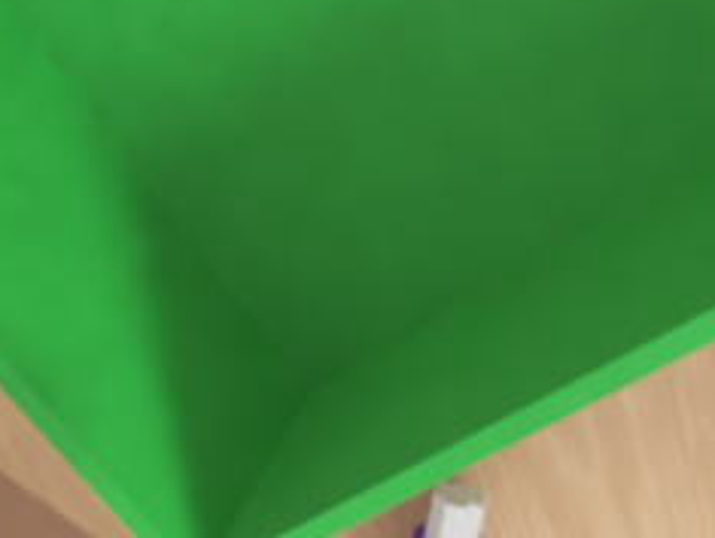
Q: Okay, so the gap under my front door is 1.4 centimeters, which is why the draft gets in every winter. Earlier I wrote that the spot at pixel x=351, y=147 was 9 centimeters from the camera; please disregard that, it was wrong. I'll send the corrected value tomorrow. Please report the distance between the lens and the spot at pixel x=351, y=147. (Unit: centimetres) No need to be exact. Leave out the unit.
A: 18
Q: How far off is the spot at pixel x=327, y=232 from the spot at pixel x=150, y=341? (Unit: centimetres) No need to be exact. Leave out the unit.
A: 4
